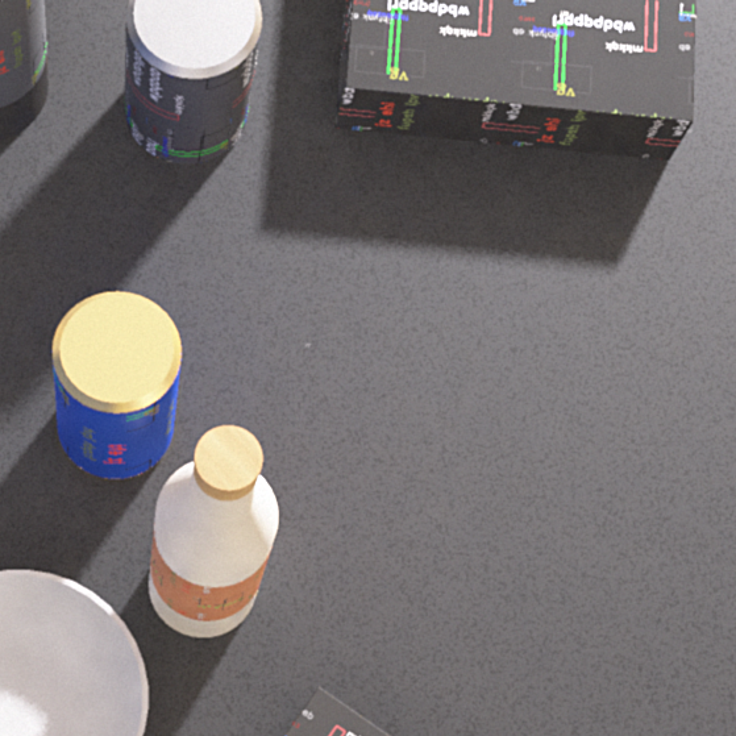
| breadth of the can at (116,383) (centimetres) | 6.2 |
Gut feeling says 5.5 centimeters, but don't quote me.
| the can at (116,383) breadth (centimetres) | 6.2 |
